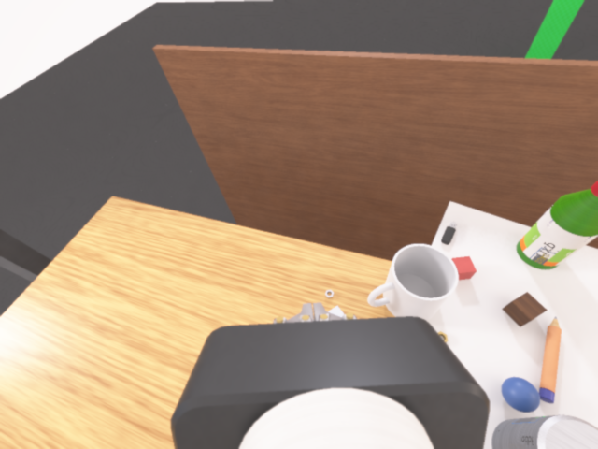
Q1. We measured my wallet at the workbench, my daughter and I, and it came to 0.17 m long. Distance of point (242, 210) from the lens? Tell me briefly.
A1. The camera is 1.245 m from point (242, 210).

